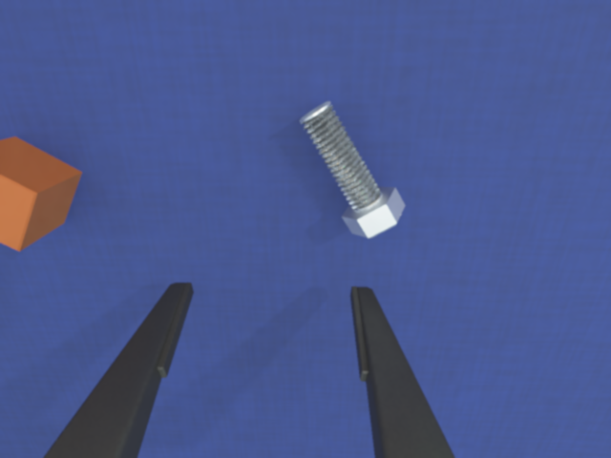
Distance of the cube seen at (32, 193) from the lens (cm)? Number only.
11.4

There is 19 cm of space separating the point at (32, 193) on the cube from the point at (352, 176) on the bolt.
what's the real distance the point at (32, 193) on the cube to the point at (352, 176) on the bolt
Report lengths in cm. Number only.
19

